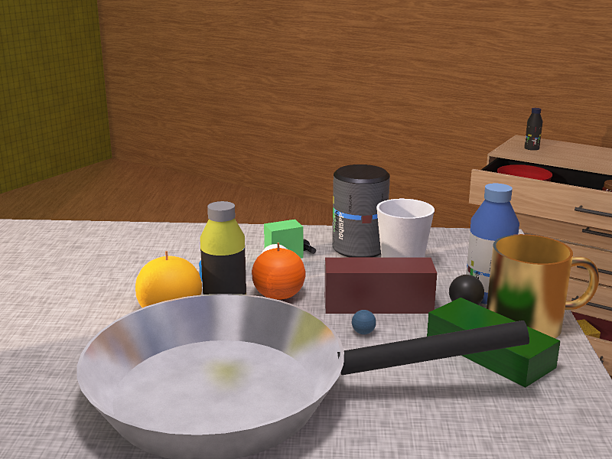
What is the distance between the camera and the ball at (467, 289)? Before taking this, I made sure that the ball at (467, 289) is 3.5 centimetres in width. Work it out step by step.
True span: about 3.5 cm (as stated)
Opposite edges: (450, 286), (483, 291)
Apparent span = sqrt((483 - 450)^2 + (291 - 286)^2) = 33 px
Focal length: about 750 px
Distance from the camera = focal length * true span / apparent span = 750 * 3.5 / 33 = 79.5 cm
